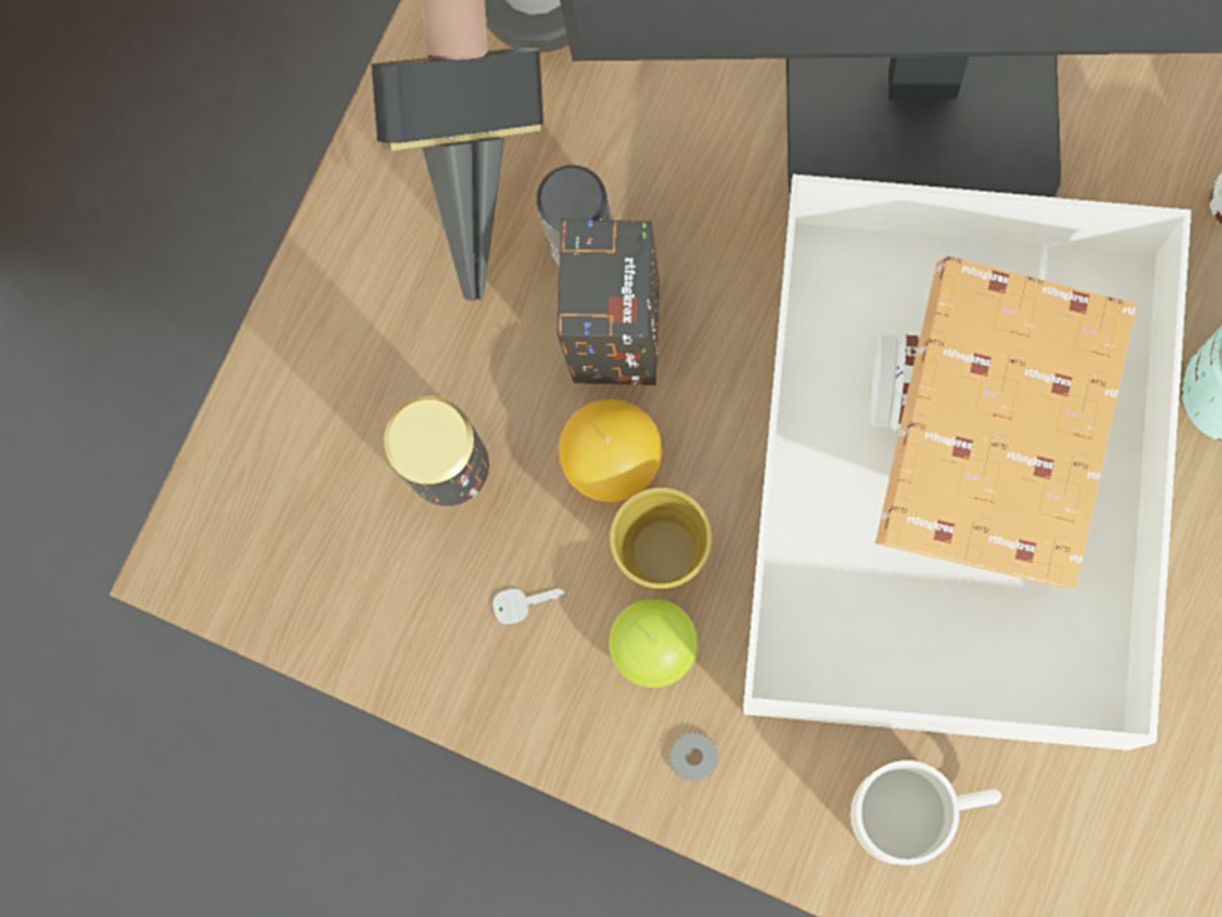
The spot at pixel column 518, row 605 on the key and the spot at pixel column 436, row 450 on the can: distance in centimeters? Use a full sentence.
From the spot at pixel column 518, row 605 on the key to the spot at pixel column 436, row 450 on the can it is 16 centimeters.
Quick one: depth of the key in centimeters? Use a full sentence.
Measured from the camera, the key is 180 centimeters away.
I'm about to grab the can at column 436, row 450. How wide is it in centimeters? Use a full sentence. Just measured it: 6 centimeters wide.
The can at column 436, row 450 measures 6 centimeters across.
